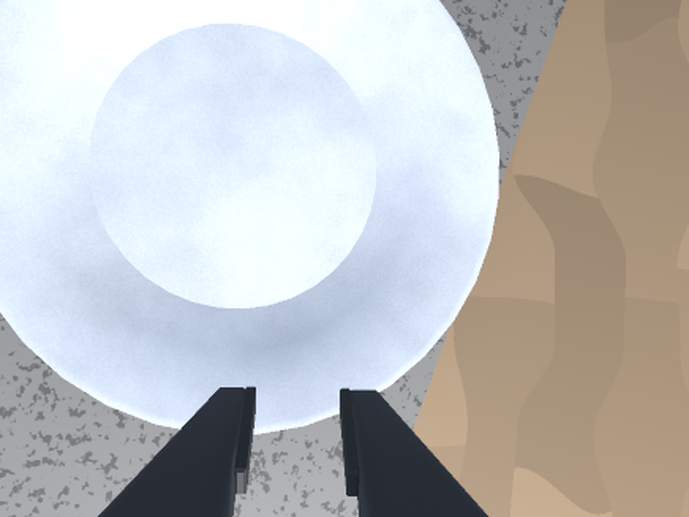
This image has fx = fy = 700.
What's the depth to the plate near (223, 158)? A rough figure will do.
25 centimetres
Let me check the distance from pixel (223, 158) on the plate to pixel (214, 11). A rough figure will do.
6 centimetres
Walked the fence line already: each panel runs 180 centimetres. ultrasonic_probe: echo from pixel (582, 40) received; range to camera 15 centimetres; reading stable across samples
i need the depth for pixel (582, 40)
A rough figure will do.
15 centimetres
